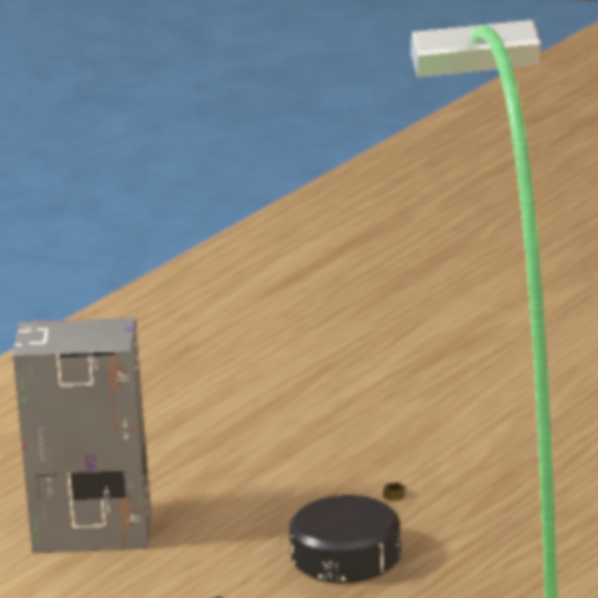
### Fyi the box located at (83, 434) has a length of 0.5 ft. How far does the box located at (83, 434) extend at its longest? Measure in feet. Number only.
0.5

